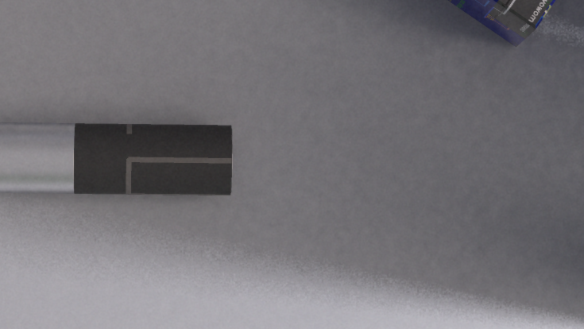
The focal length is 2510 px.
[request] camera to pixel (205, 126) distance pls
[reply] 29.2 in
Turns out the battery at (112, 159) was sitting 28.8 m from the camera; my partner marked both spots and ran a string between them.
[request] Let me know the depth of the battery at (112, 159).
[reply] I think there's been a mix-up: it looks like 28.8 in, not 28.8 m.
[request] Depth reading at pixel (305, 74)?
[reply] 29.9 in
